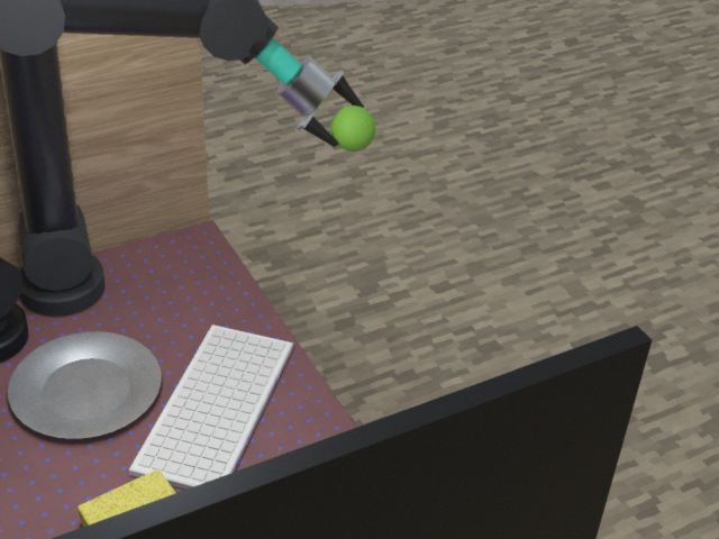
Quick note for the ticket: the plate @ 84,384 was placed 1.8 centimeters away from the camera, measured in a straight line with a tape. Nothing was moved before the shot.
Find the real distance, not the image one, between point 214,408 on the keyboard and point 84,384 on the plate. Roughly 20 centimeters in a straight line.
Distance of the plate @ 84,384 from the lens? 1.8 centimeters can't be right. It looks like about 162 centimeters.
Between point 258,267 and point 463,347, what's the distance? Around 66 centimeters.
